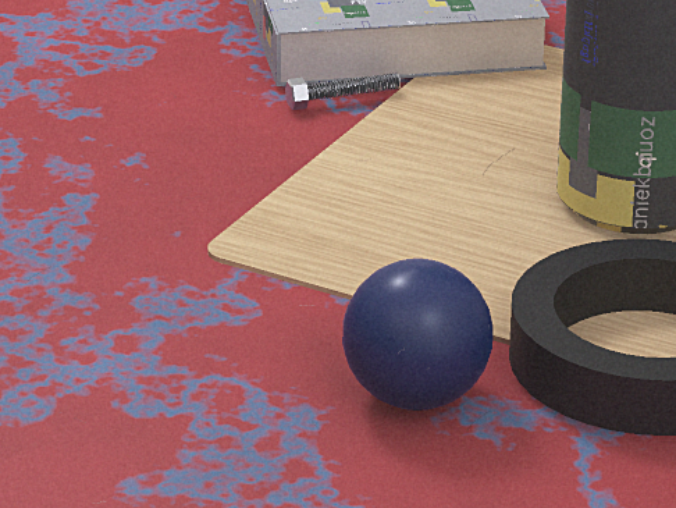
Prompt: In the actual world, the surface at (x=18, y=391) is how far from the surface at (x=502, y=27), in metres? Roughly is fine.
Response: ~0.35 meters

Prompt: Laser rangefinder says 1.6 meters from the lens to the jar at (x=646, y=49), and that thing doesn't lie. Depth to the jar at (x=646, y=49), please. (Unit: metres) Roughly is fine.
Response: 1.6 meters

